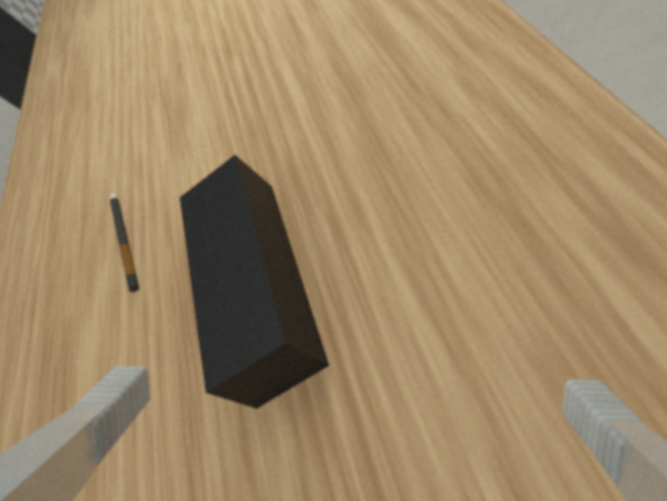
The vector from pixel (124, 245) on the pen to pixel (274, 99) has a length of 17 cm.
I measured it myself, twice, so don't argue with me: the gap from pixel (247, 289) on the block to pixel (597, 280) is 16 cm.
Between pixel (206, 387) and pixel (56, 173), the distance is 44 cm.
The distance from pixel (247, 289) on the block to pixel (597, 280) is 16 cm.
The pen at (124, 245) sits 40 cm from the camera.
